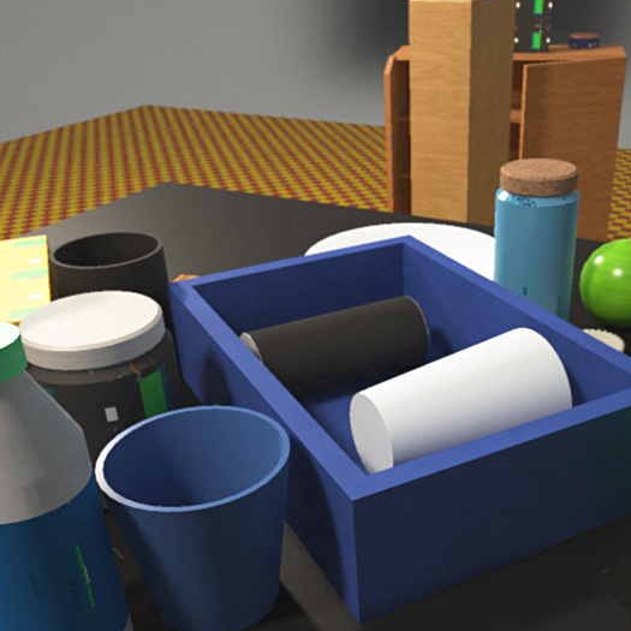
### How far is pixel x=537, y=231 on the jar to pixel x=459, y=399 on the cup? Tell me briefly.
Estimated: 208mm.

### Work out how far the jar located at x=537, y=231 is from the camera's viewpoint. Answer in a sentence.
It's about 614mm away.

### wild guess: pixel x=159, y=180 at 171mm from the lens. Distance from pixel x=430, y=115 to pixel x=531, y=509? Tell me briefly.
Around 1549mm, point to point.

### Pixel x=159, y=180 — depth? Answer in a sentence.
Pixel x=159, y=180 sits about 4634mm away.

